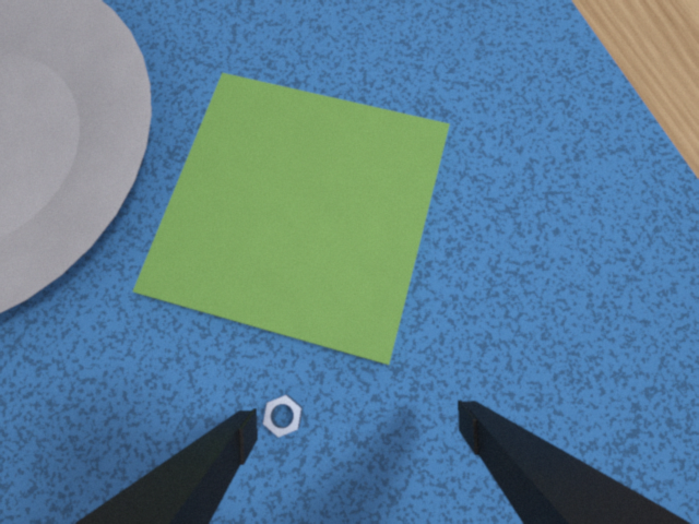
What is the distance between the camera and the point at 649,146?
19.4 centimetres
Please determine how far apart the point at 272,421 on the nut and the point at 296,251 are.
6.6 centimetres
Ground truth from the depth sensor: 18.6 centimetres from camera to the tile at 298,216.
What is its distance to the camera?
18.6 centimetres
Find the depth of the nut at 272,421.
16.5 centimetres
